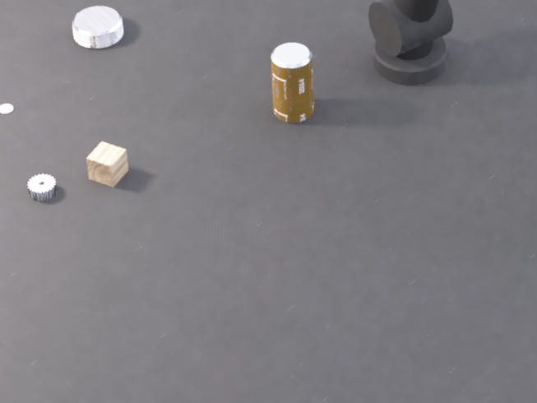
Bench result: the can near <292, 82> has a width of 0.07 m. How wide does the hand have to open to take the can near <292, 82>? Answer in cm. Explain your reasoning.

Physical span = 7.0 cm (from the question)
Answer: 7.0 cm
